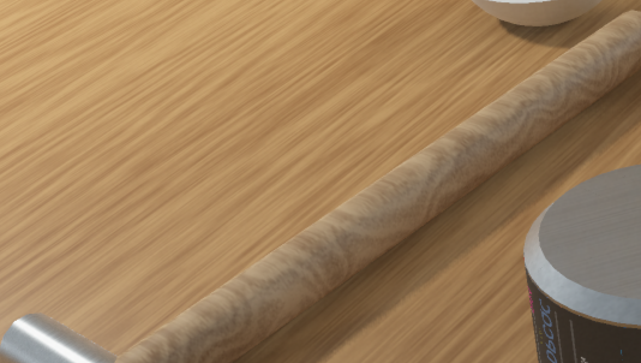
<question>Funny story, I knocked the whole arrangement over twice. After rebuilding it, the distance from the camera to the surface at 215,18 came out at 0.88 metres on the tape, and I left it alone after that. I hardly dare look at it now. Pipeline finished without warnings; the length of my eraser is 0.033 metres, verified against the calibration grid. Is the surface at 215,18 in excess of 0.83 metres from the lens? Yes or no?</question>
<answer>Yes.</answer>
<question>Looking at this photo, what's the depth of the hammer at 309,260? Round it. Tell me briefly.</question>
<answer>Depth: 0.6 metres.</answer>
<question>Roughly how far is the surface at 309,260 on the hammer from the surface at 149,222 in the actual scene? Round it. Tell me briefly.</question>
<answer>Straight line: 0.12 metres.</answer>
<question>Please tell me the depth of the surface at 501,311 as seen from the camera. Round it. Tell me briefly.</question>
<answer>It's 0.58 metres away.</answer>
